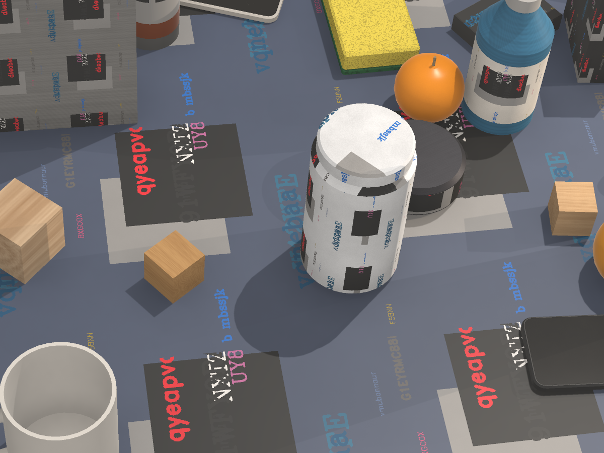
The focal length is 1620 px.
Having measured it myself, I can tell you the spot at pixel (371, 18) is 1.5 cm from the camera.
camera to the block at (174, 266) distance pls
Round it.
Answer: About 1.3 meters from the camera.
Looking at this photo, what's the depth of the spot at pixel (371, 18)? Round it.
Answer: 1.5 cm can't be right. It looks like about 1.5 meters.
